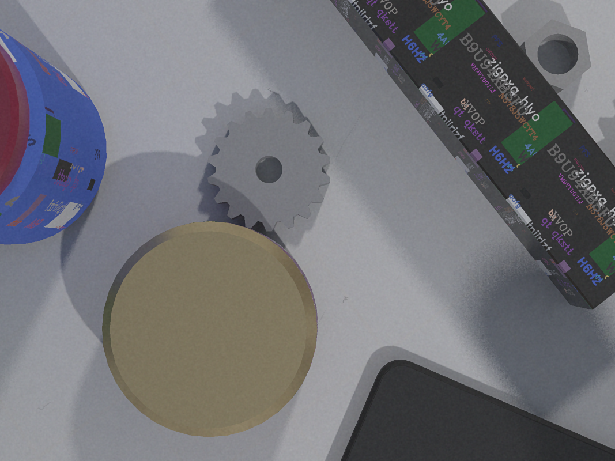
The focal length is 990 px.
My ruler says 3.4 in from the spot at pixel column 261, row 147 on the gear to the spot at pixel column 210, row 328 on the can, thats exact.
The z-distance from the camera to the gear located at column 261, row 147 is 17.6 in.
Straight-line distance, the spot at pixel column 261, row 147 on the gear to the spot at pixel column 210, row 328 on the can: 3.4 in.
